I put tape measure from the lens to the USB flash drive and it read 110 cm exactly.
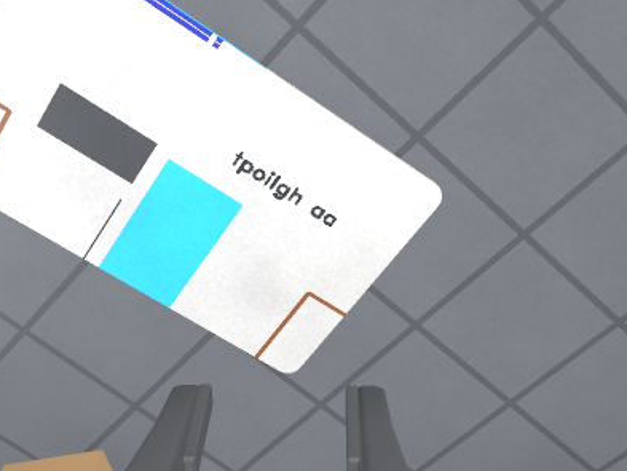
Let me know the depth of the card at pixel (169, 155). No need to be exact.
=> approximately 14 cm
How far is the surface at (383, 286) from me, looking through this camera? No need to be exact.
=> approximately 15 cm
